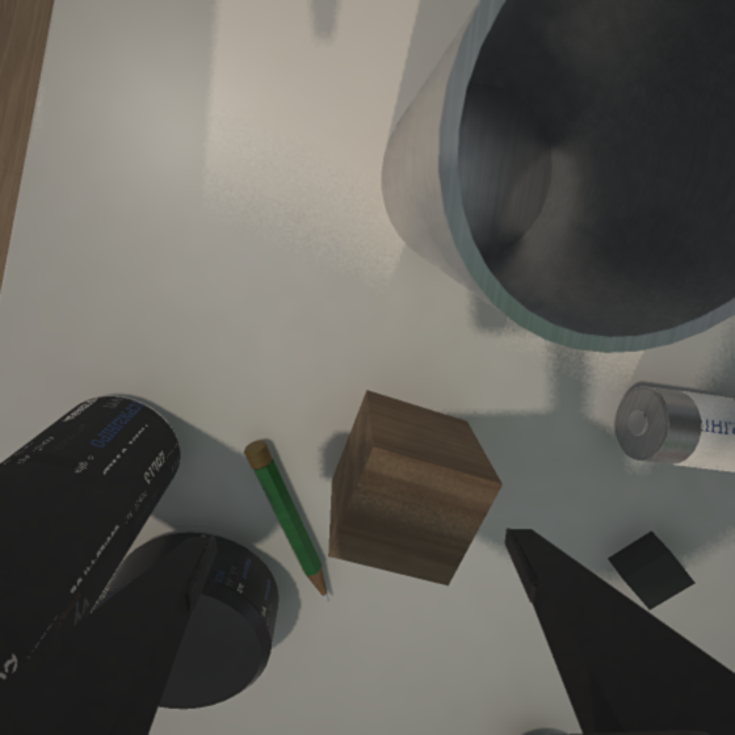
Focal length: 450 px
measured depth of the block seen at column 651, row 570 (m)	0.23
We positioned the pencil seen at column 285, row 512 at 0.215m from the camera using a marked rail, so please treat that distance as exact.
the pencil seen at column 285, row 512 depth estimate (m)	0.215
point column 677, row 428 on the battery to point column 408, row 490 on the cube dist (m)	0.116
